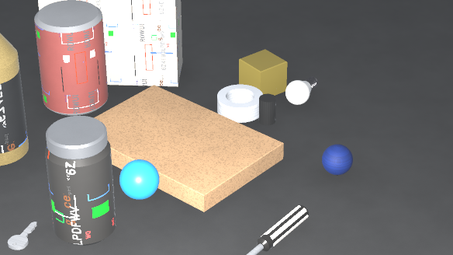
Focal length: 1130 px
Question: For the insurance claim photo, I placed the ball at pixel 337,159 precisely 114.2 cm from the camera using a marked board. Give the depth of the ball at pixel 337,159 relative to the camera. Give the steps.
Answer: Distance = 114.2 cm (given)
Answer: 114.2 cm
